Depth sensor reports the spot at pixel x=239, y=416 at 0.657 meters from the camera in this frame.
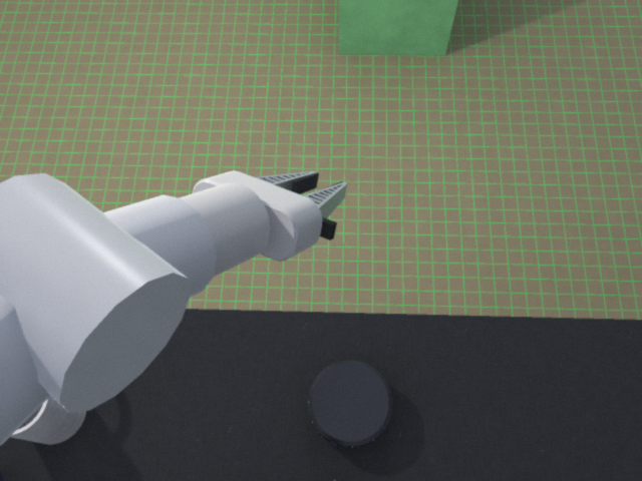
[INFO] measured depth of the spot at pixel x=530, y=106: 1.769 meters
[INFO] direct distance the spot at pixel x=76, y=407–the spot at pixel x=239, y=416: 0.411 meters
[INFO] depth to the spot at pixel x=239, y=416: 0.657 meters
